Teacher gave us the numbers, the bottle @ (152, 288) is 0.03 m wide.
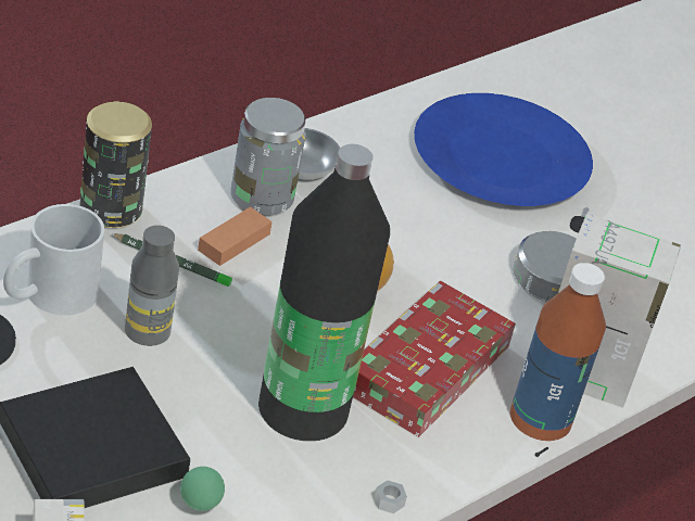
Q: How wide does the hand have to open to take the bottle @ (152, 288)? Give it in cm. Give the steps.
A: Actual span ≈ 3.0 cm (as stated)
No estimate is needed, so the answer is 3.0 cm.
